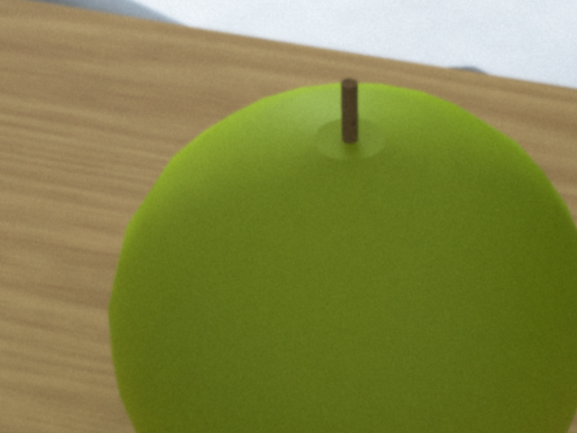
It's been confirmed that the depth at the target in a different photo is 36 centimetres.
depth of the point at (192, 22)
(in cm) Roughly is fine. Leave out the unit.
144

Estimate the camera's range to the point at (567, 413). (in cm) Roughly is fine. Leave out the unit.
45

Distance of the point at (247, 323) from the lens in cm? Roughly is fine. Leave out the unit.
43

